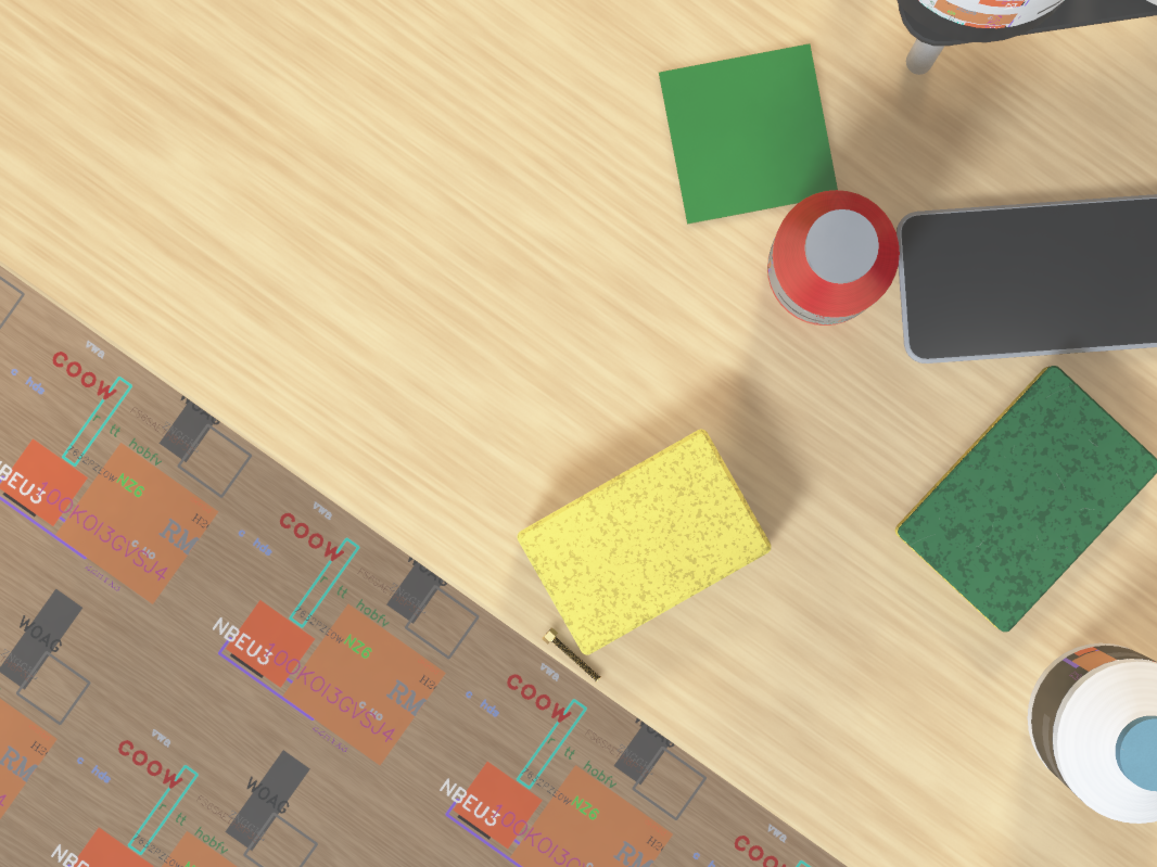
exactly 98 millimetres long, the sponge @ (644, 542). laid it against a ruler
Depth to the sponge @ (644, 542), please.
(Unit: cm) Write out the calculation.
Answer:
Actual size ≈ 9.8 cm (from the question)
Edge pixels: (550, 595), (738, 488)
Apparent size = √((738 - 550)² + (595 - 488)²) = 216 px
Focal length ≈ 2700 px
Depth = focal length · actual size / apparent size = 2700 · 9.8 / 216 = 122.5 cm
